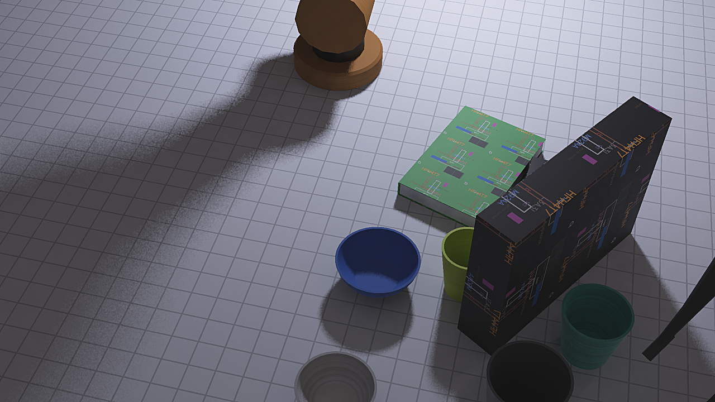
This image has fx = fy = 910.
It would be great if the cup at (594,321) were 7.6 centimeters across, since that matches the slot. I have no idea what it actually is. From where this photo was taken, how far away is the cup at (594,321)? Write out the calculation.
Physical span: about 8.1 cm
Endpoints: (561, 325), (632, 327)
Apparent span = sqrt((632 - 561)^2 + (327 - 325)^2) = 71 px
Distance = focal length * physical span / apparent span = 910 * 8.1 / 71 = 103.8 cm
